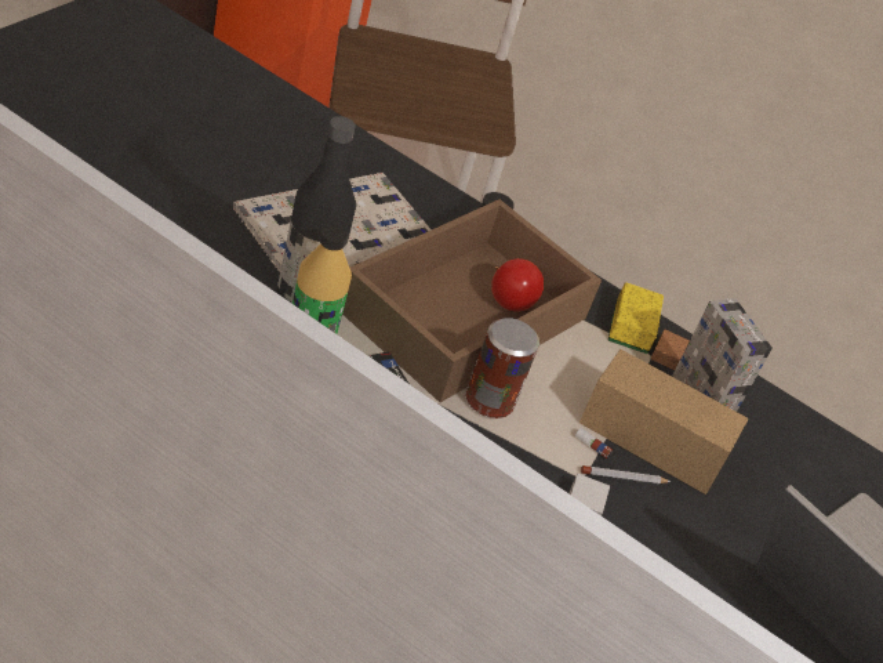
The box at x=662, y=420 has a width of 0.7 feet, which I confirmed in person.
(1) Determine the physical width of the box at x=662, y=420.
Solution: 0.7 feet
